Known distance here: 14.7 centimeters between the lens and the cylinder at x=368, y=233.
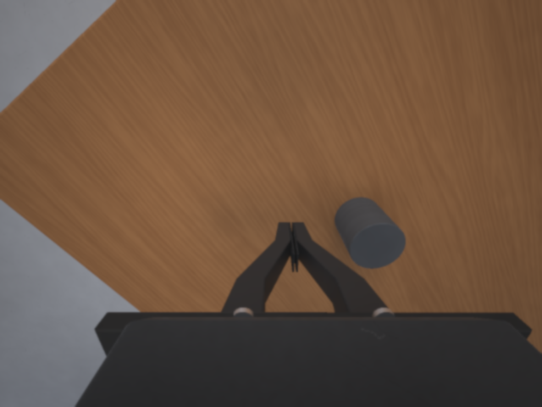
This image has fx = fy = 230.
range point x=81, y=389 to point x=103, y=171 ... 234.6 centimeters
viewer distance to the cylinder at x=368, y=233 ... 14.7 centimeters
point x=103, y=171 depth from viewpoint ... 17 centimeters
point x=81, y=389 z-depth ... 165.9 centimeters
